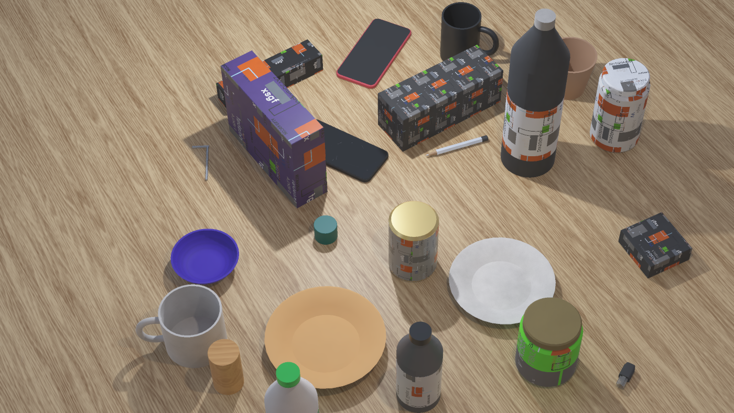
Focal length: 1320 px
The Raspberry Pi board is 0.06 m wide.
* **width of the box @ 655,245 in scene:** 0.08 m.
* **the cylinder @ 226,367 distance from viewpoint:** 1.81 m.
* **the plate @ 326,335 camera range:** 1.93 m.
